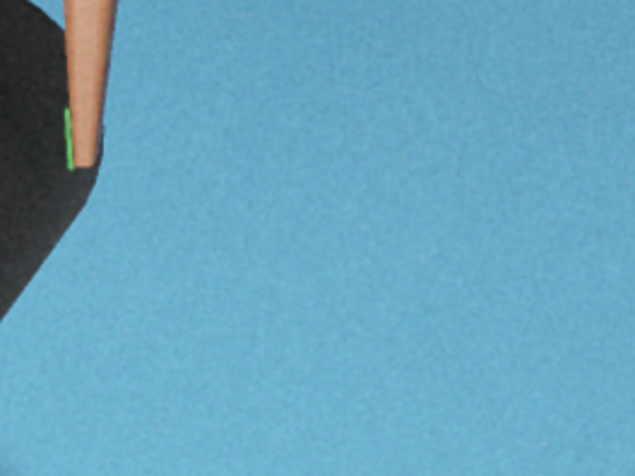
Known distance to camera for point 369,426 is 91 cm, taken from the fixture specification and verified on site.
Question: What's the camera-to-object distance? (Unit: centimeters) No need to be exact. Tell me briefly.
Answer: 91 cm.

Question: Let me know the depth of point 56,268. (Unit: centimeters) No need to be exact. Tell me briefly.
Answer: The camera is 92 cm from point 56,268.

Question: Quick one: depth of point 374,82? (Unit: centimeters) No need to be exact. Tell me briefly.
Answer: It's 95 cm away.

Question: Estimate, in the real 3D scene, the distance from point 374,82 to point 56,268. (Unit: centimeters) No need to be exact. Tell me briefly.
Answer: 10 cm

